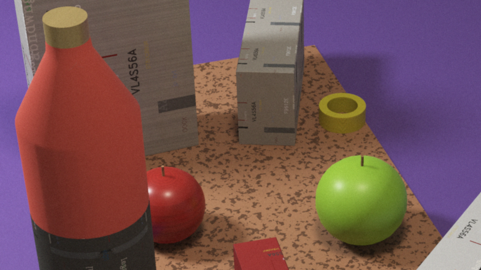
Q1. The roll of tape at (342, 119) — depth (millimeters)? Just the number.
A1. 1281

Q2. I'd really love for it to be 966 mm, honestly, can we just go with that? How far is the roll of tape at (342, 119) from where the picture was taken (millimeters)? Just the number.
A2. 1281

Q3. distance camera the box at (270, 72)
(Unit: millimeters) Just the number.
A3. 1222

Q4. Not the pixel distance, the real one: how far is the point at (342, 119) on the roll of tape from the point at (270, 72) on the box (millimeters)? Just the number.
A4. 101

